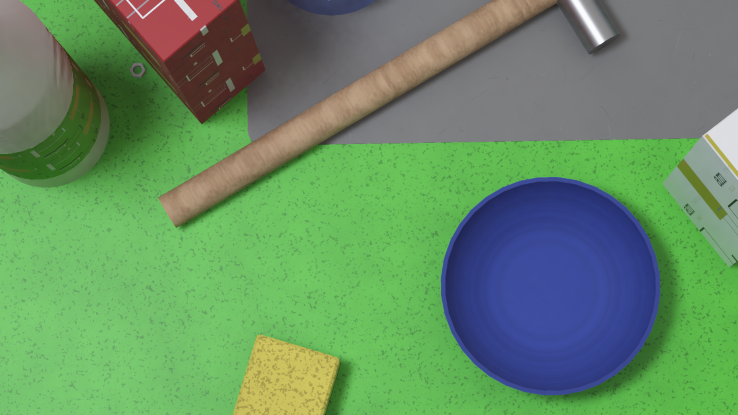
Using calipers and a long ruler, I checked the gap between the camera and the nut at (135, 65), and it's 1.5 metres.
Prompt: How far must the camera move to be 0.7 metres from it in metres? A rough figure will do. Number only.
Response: 0.8

